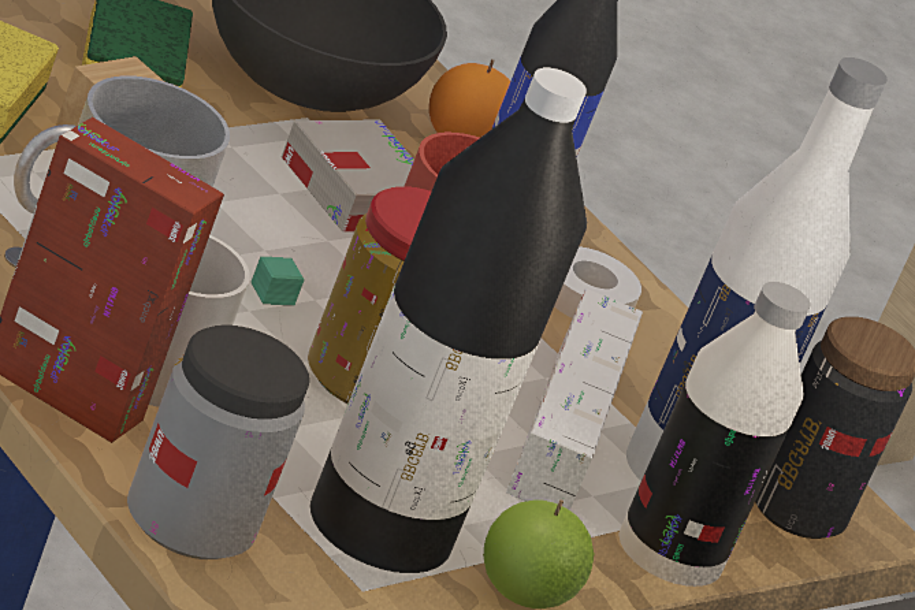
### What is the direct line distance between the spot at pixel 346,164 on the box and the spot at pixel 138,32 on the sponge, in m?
roughly 0.18 metres

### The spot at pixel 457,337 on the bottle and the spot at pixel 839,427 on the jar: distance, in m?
roughly 0.32 metres

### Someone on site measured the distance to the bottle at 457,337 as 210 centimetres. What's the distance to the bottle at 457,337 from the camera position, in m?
2.1 metres

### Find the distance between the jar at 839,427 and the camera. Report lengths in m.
roughly 2.31 metres

